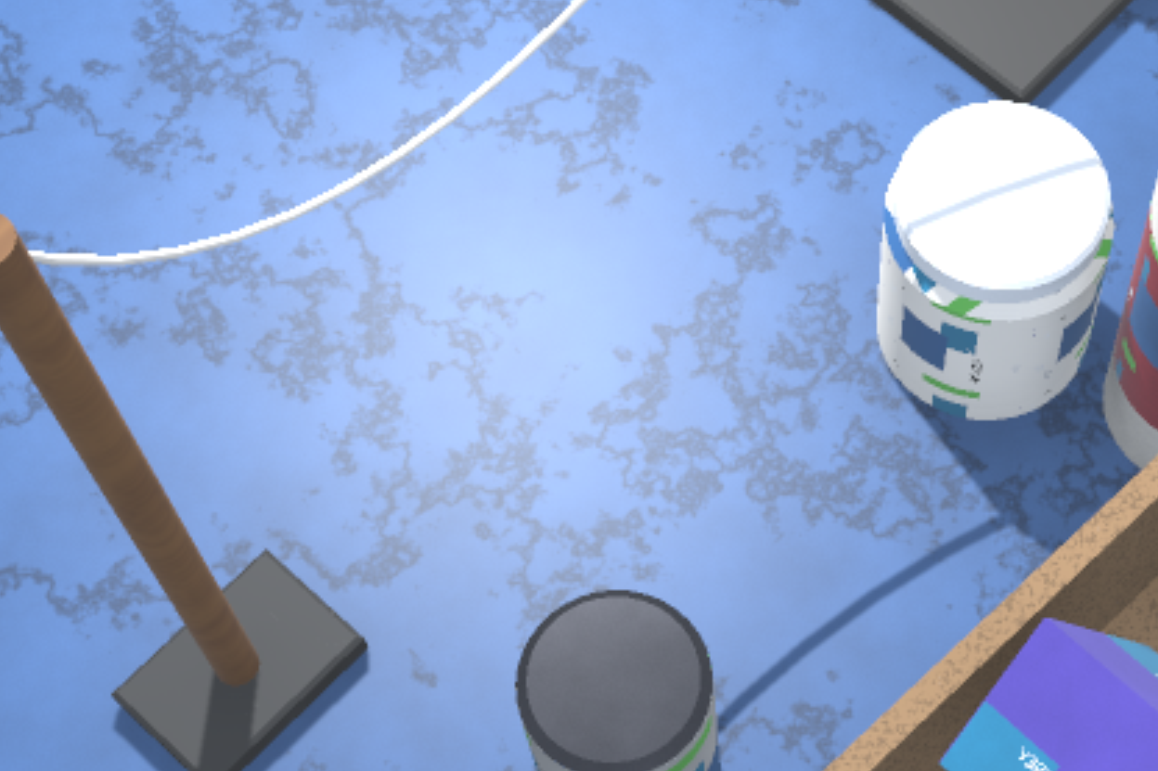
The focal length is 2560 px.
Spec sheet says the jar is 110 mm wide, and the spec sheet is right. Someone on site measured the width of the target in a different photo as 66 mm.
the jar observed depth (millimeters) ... 1239
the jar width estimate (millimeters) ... 110
